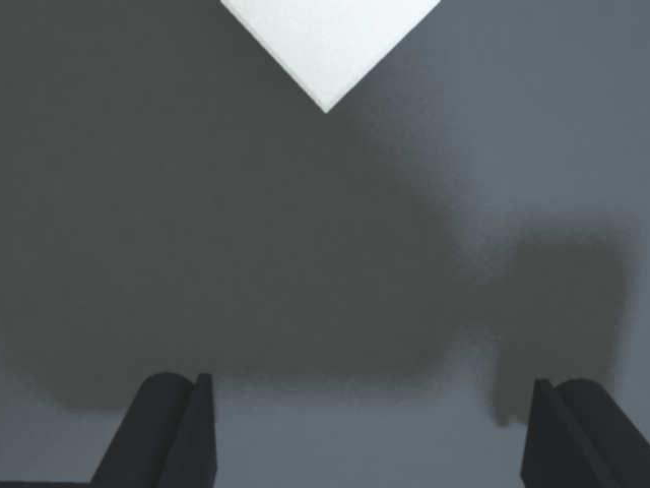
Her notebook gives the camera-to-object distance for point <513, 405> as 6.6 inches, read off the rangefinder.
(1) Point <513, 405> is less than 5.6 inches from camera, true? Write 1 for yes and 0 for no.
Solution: 0
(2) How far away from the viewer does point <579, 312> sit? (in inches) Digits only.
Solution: 6.3
